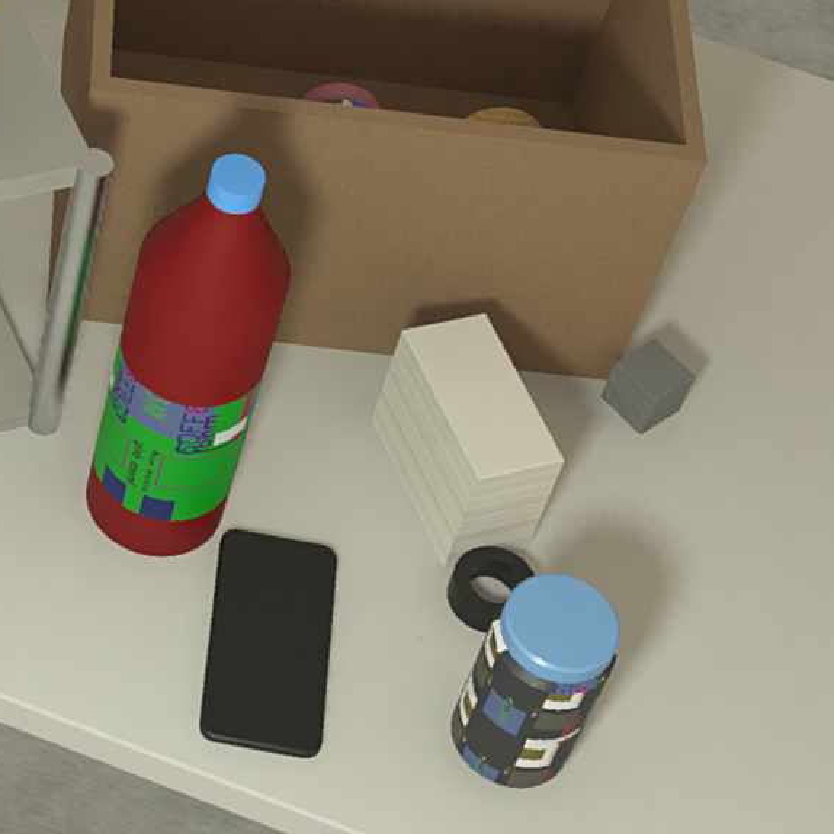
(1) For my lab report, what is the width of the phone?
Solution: about 0.07 m
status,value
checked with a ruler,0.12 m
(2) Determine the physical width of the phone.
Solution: 0.12 m
